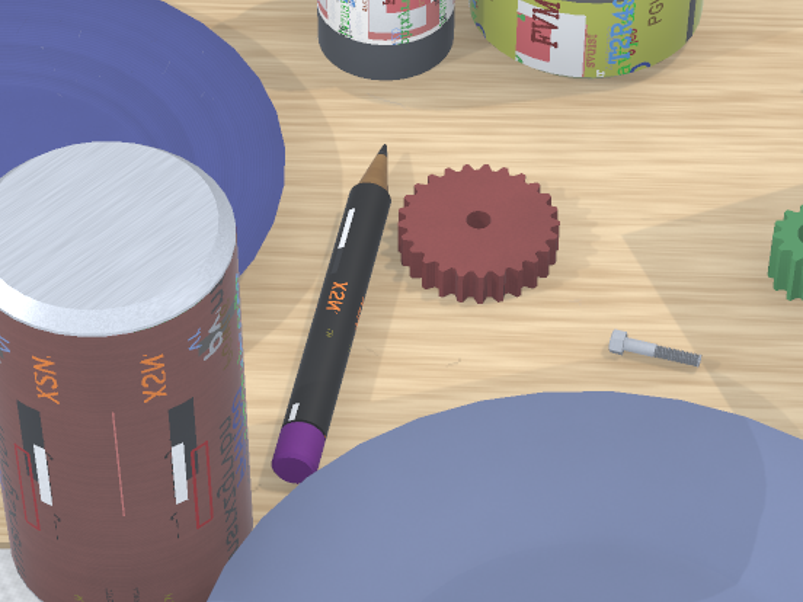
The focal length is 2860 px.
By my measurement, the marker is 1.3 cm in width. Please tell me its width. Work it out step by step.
Real size = 1.3 cm (your figure)
Answer: 1.3 cm
